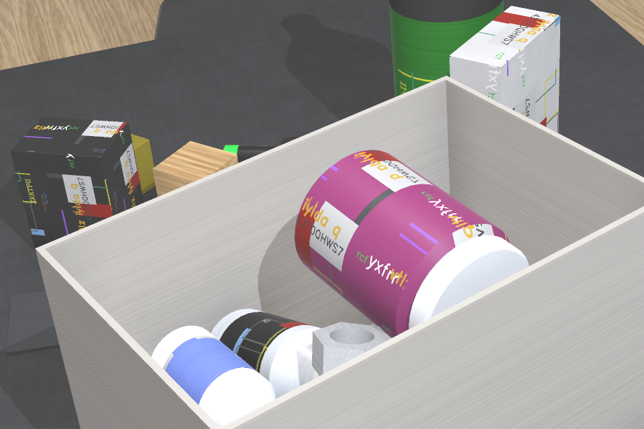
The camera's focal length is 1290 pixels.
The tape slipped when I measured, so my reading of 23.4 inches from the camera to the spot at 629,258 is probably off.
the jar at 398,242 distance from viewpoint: 27.4 inches
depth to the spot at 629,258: 28.3 inches
